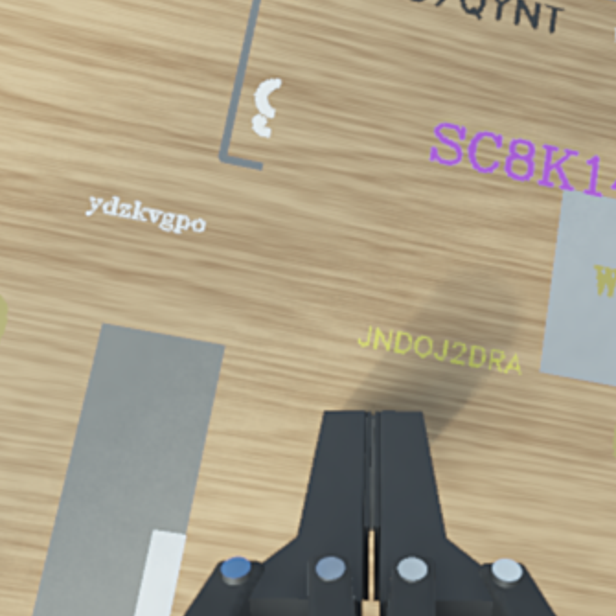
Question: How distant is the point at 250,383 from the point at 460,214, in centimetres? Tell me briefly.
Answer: Just about 10.8 cm.

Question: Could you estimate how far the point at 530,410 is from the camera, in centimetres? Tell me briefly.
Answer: About 27.2 cm.

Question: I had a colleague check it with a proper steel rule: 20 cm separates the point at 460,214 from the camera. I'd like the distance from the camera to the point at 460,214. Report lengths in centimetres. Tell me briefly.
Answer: Using the given value, 20 cm.

